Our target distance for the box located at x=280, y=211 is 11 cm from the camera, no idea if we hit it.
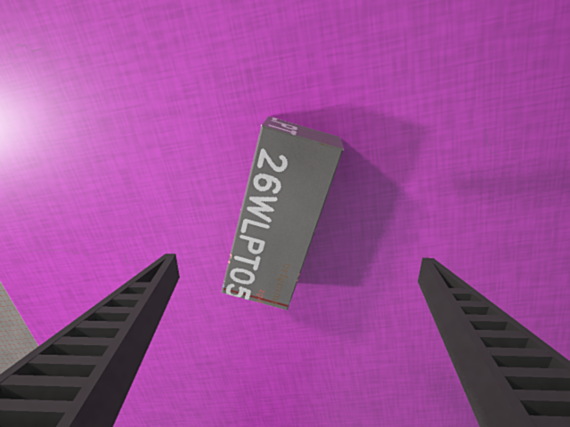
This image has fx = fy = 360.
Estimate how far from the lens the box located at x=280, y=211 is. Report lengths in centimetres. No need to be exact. about 16 cm
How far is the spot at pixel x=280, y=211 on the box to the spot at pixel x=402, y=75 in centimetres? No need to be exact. about 8 cm
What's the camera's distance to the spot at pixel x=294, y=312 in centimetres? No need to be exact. about 21 cm
